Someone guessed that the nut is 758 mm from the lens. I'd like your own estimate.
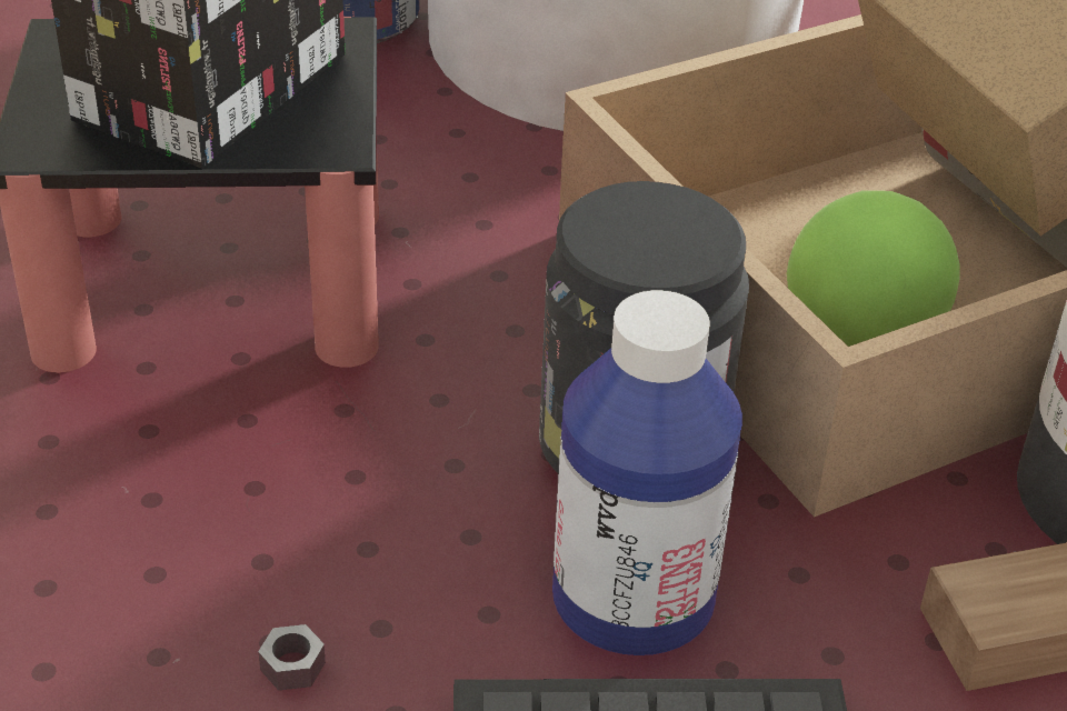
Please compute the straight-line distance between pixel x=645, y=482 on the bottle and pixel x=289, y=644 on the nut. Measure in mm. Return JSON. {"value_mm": 141}
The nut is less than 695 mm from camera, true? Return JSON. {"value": true}
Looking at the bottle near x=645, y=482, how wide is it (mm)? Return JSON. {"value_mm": 57}
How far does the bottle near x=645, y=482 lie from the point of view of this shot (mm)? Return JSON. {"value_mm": 552}
